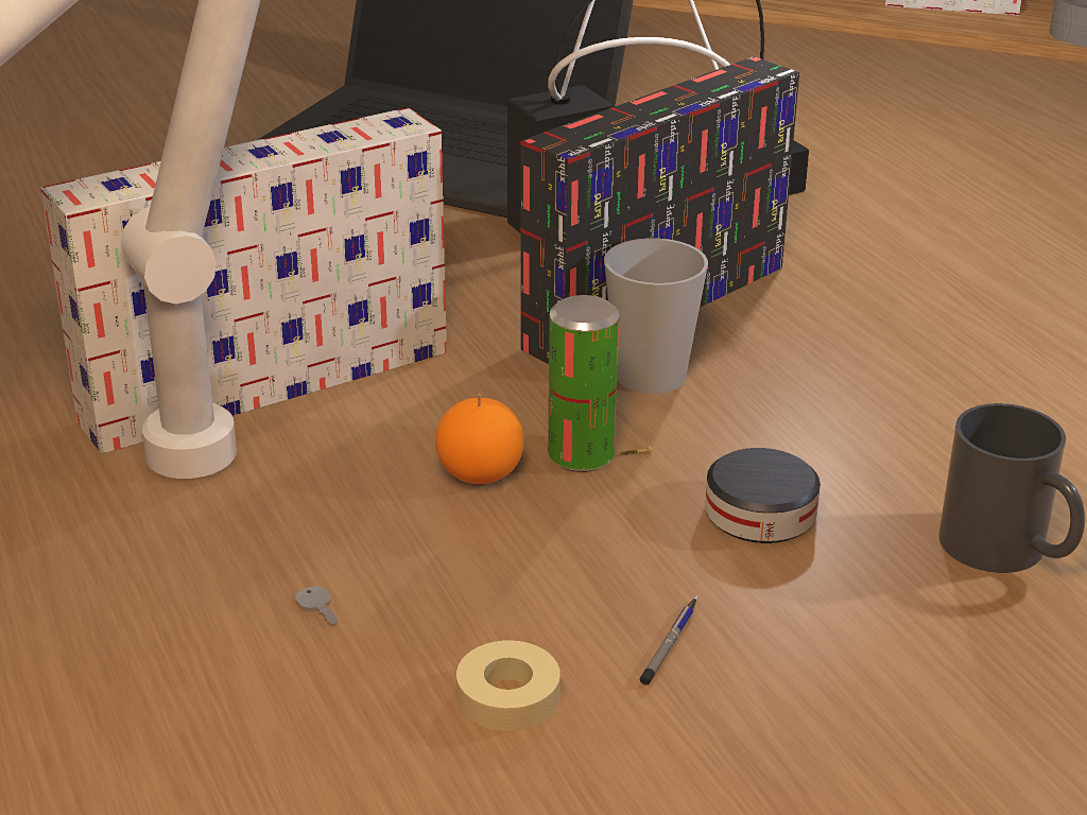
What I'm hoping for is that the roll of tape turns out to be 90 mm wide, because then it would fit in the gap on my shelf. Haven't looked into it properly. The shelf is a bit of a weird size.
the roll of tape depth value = 1107 mm.
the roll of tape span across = 67 mm.
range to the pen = 1177 mm.
